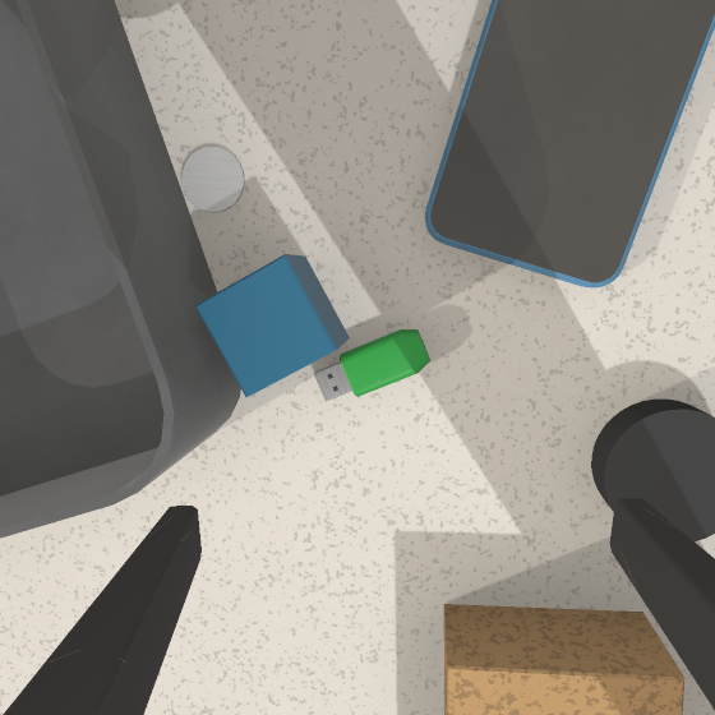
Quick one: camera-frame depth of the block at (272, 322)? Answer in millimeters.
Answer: roughly 204 millimetres
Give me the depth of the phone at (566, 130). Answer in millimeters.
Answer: roughly 212 millimetres
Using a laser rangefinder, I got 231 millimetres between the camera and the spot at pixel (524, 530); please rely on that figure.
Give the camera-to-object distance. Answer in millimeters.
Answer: 231 millimetres
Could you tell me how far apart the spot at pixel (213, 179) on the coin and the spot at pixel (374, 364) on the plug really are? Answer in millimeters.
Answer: roughly 90 millimetres
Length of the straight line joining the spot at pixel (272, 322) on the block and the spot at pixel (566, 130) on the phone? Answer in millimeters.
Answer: roughly 116 millimetres
